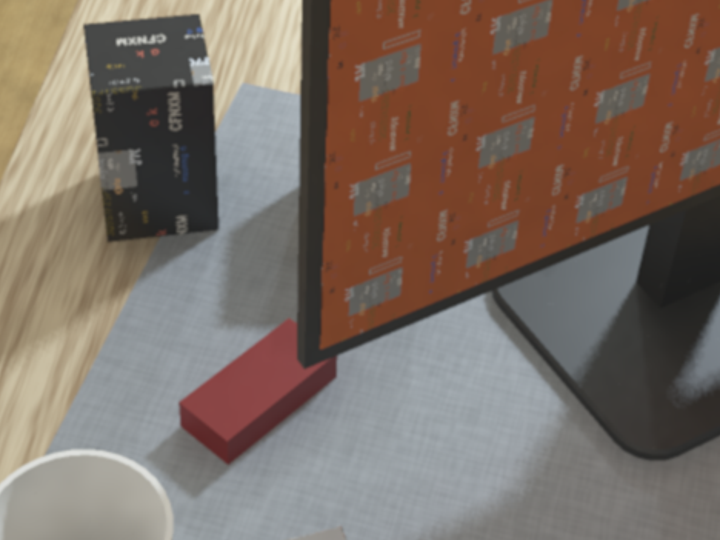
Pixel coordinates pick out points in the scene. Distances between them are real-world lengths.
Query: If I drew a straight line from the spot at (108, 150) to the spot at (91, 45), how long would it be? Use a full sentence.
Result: The segment joining the spot at (108, 150) and the spot at (91, 45) has a length of 64 millimetres.
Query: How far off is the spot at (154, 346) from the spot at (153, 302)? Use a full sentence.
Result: As the crow flies, the spot at (153, 302) to the spot at (154, 346) is 36 millimetres.
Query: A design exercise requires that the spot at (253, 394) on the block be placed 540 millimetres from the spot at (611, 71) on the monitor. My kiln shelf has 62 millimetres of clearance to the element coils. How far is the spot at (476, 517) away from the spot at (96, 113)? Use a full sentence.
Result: The direct distance between the spot at (476, 517) and the spot at (96, 113) works out to 322 millimetres.
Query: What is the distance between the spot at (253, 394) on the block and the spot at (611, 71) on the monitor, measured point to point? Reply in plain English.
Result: Straight-line distance, the spot at (253, 394) on the block to the spot at (611, 71) on the monitor: 278 millimetres.
